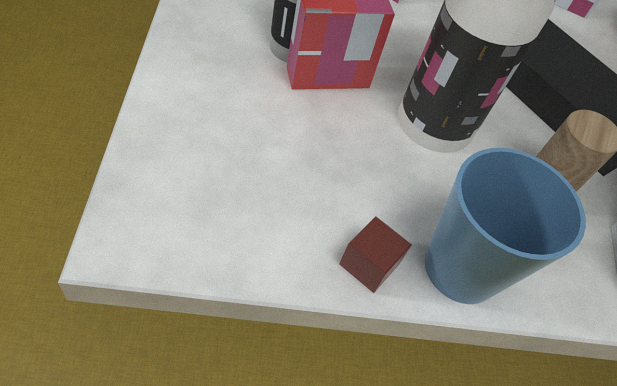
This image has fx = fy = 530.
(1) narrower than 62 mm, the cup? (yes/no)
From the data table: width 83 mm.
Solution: no
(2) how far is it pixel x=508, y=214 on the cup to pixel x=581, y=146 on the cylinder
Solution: about 57 mm
